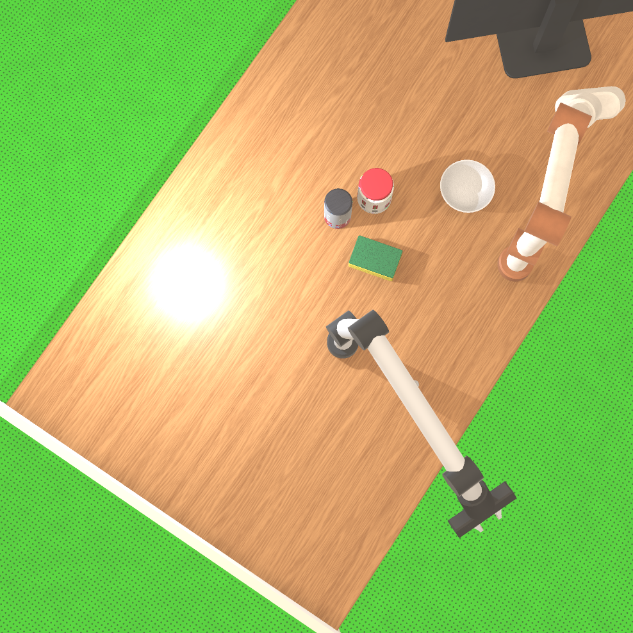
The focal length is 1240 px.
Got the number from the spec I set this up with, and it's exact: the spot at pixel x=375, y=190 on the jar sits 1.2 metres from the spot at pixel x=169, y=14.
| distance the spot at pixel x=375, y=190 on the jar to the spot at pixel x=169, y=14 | 1.2 metres |
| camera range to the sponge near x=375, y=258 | 2.27 metres |
